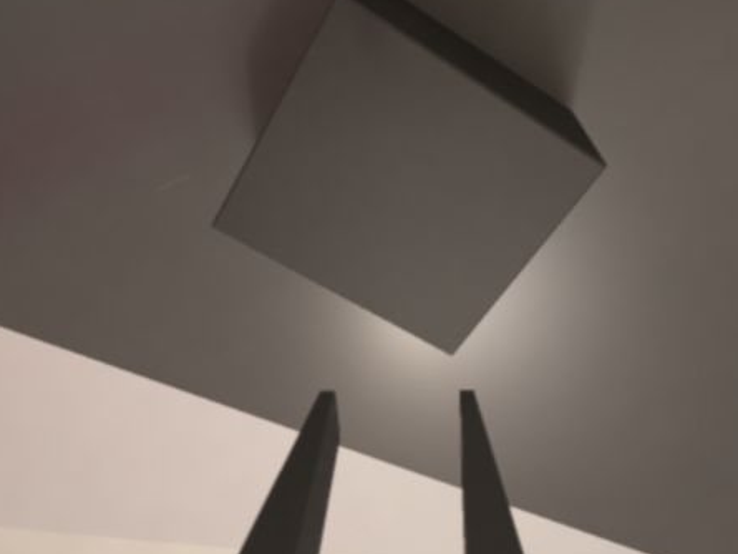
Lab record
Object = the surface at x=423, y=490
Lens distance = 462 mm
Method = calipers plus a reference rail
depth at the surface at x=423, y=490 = 462 mm
